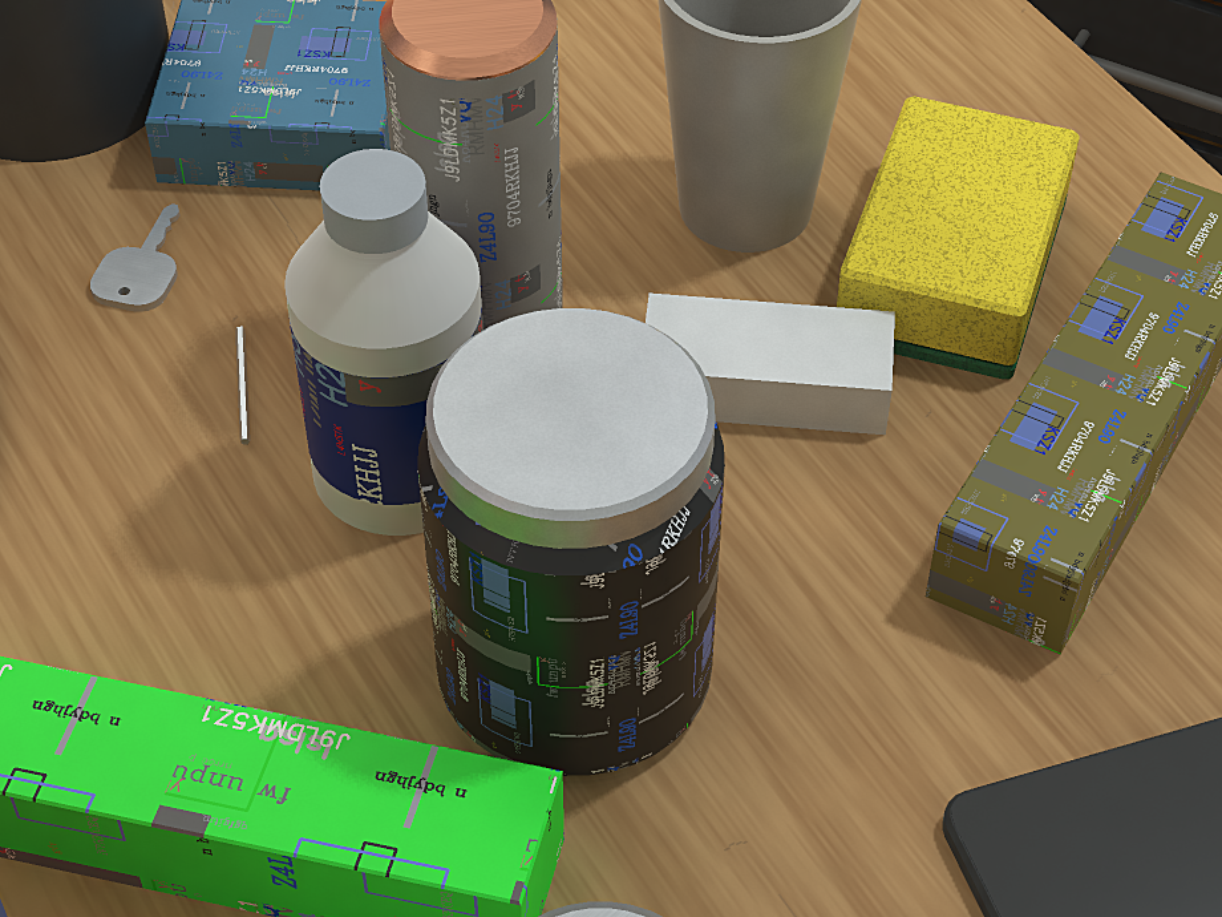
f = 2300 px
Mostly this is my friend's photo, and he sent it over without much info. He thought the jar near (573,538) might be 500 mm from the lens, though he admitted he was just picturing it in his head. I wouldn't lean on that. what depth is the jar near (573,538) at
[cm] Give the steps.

Physical span ~ 7.9 cm
Edge pixels: (425, 542), (719, 542)
Span in pixels = 719 - 425 = 294 px
Depth = focal length * physical span / span in pixels = 2300 * 7.9 / 294 = 61.8 cm
